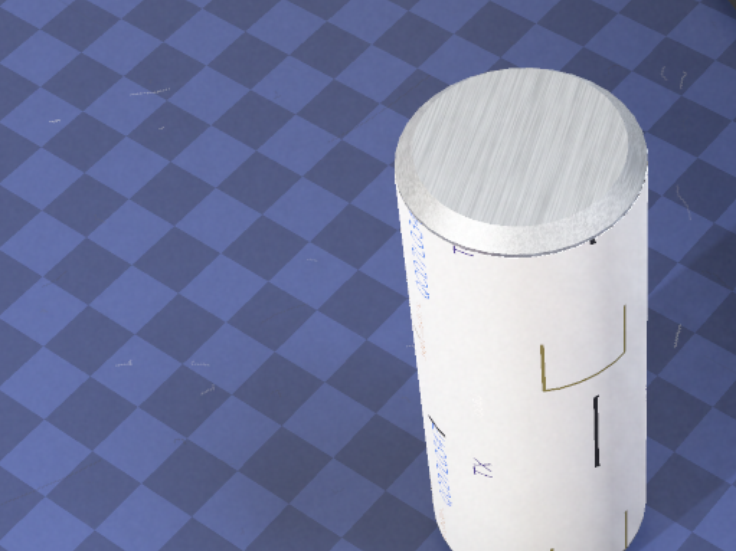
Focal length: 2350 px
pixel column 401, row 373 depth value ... 62cm.
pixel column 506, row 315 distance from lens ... 49cm.
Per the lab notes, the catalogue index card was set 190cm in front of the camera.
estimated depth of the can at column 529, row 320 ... 49cm.
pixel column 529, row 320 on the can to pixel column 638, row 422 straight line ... 7cm.
